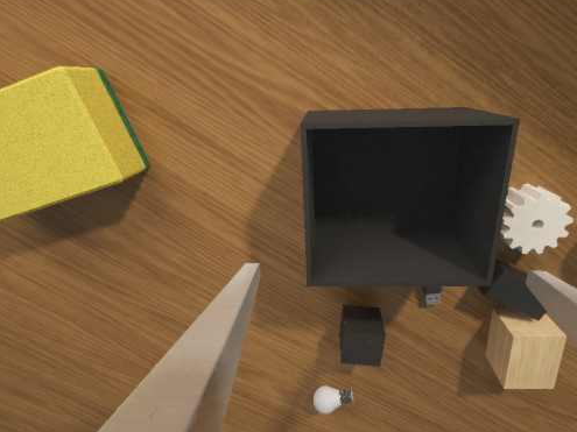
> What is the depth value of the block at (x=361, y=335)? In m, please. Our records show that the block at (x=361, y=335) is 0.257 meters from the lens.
0.257 meters
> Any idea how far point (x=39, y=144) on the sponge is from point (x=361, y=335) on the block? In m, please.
roughly 0.256 meters
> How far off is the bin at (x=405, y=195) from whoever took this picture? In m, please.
roughly 0.237 meters
